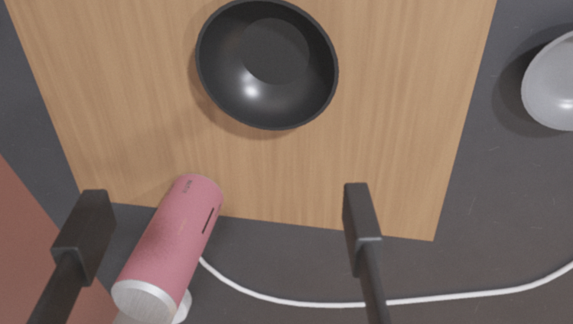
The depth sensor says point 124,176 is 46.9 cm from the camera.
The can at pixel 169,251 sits 37.1 cm from the camera.
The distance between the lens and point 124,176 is 46.9 cm.
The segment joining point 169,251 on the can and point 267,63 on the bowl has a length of 16.8 cm.
